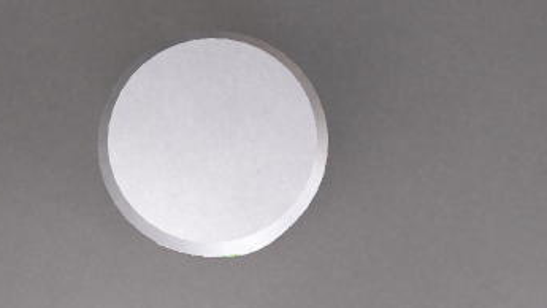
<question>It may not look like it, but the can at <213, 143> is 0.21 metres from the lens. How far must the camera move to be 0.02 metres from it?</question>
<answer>0.19 metres</answer>
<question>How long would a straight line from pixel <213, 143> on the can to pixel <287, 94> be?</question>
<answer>0.029 metres</answer>
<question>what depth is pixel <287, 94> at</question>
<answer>0.213 metres</answer>
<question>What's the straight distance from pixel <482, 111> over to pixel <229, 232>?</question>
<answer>0.176 metres</answer>
